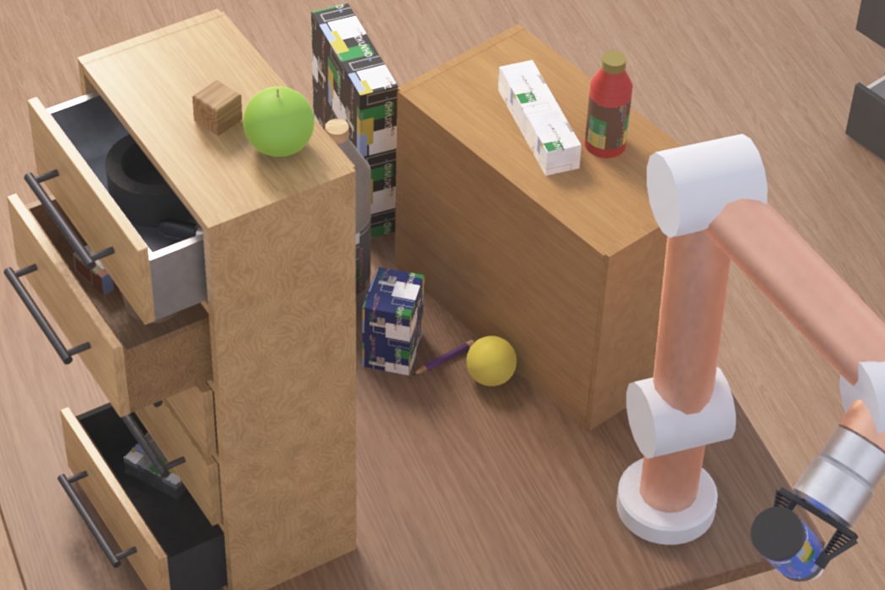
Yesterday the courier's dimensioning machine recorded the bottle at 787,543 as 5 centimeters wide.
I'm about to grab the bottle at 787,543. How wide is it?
5 centimeters
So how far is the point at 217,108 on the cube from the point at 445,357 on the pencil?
69 centimeters
